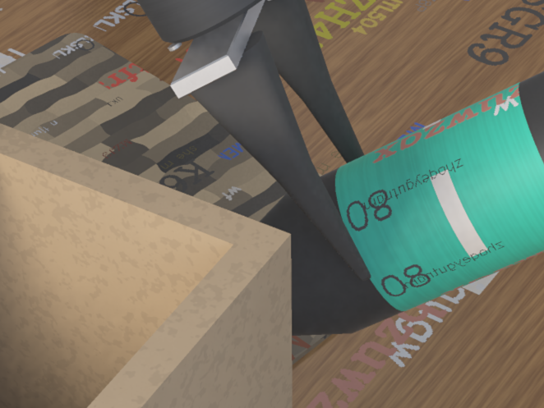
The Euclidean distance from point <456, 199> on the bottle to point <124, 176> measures 128 mm.
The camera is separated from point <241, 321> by 427 mm.
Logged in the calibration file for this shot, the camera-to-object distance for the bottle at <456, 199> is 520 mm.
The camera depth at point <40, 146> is 467 mm.
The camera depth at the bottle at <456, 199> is 520 mm.
